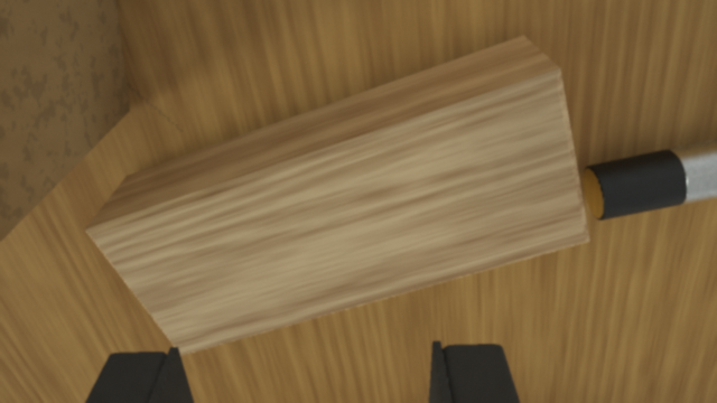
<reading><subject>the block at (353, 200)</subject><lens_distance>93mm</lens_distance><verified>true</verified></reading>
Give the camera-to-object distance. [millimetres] 93
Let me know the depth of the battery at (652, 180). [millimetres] 105
